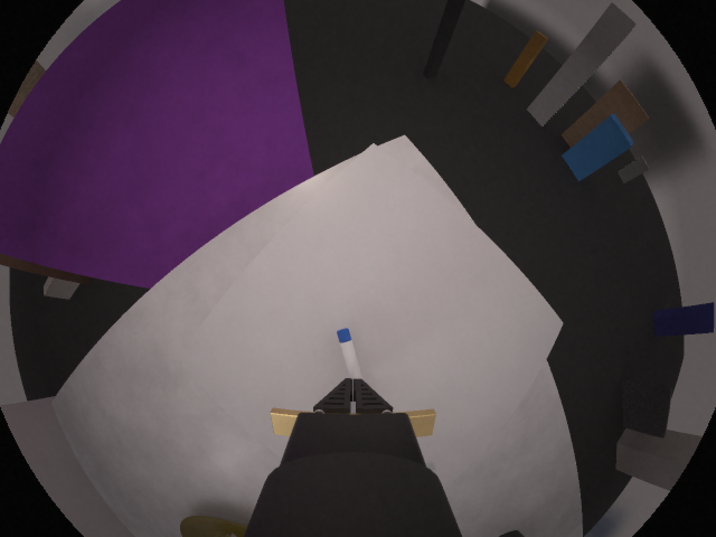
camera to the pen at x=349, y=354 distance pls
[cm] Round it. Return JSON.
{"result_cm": 17}
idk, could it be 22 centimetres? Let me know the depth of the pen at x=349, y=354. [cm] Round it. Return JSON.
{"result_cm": 17}
